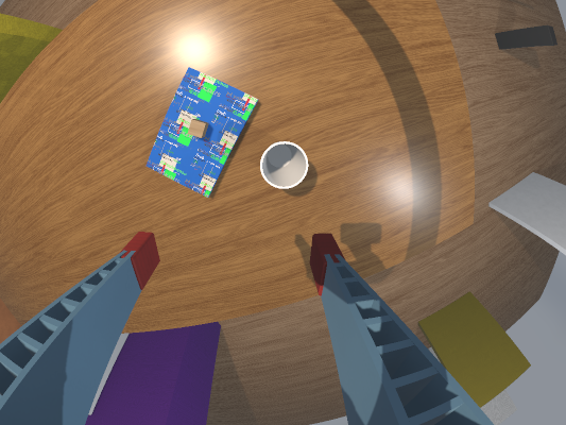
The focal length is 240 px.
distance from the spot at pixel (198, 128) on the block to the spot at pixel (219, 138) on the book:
42 mm.
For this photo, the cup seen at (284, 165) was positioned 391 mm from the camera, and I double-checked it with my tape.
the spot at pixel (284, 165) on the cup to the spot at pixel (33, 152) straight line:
586 mm.
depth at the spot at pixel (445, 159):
418 mm.
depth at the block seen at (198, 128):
319 mm.
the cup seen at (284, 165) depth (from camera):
391 mm.
